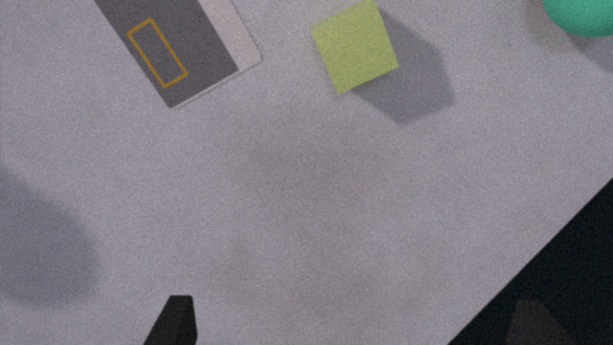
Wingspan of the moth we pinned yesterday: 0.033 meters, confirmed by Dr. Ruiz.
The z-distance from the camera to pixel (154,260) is 0.244 meters.
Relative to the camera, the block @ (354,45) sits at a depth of 0.164 meters.
